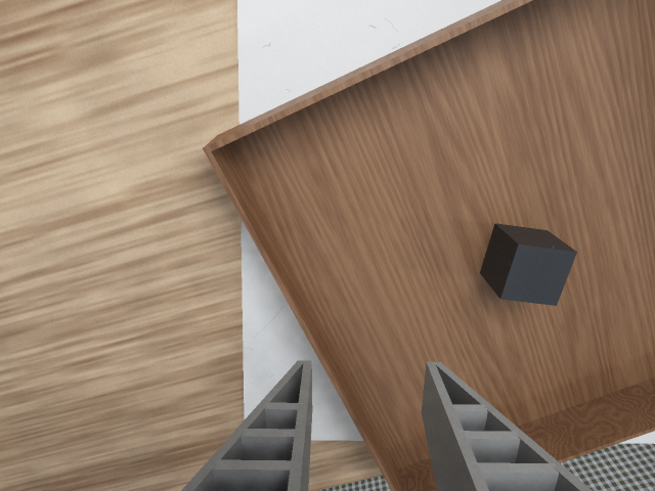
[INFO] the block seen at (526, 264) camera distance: 23.1cm.
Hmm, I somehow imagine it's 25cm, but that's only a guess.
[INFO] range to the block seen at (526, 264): 23.1cm.
